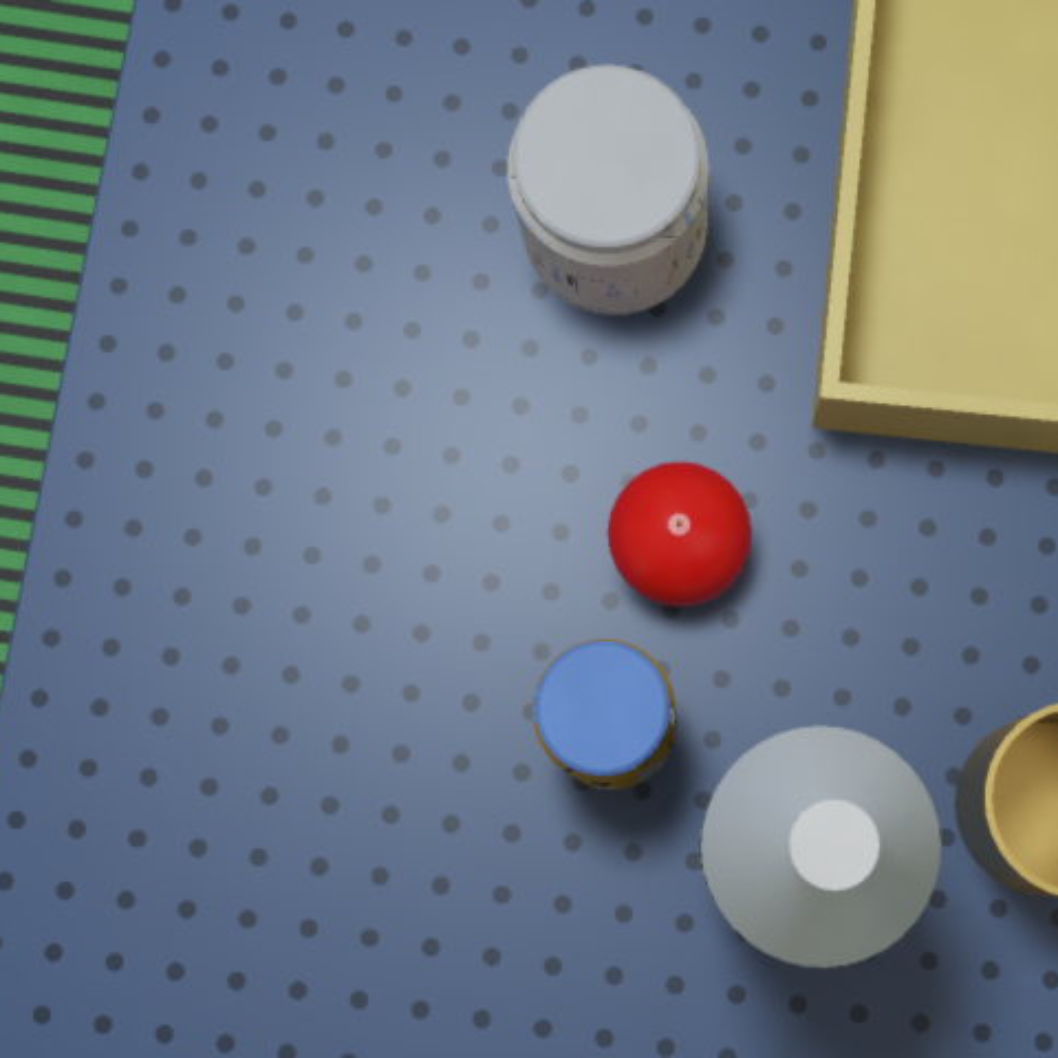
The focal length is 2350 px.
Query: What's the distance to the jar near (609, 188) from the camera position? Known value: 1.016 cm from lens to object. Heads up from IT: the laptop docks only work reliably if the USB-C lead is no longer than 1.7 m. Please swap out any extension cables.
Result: That 1.016 cm doesn't fit this picture. I'd estimate 1.016 m.
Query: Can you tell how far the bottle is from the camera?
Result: 0.788 m
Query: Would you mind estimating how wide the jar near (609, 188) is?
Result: 0.085 m
